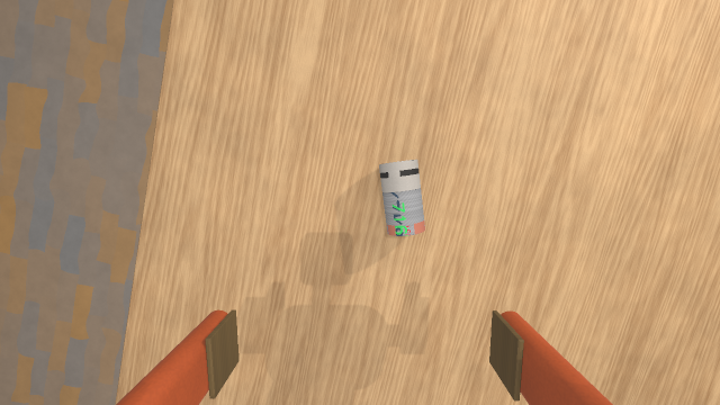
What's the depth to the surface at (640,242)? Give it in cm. I'd estimate 27 cm.
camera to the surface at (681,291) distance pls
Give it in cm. Somewhere near 27.5 cm.
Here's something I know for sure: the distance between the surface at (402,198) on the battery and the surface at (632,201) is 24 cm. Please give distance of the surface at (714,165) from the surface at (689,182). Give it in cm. I get 2.9 cm.
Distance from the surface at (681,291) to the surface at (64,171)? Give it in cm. It comes to 145.1 cm.
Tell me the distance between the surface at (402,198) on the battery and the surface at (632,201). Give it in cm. Straight line: 24 cm.
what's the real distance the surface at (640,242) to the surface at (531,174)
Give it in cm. It comes to 13.5 cm.
